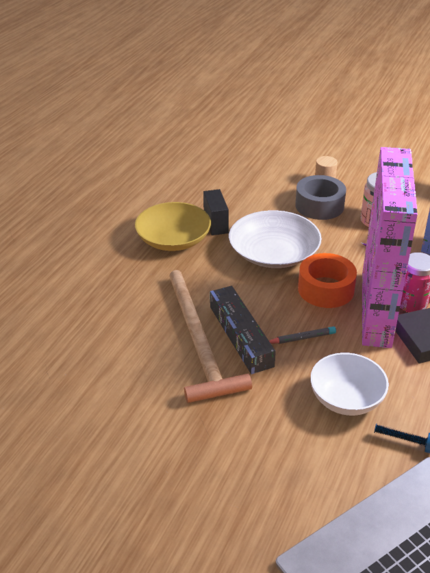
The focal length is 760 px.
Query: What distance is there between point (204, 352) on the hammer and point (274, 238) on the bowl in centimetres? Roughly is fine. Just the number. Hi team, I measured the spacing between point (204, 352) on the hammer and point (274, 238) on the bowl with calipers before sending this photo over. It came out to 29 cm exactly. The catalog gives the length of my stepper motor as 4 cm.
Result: 29
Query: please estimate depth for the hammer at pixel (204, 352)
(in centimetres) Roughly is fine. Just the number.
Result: 97
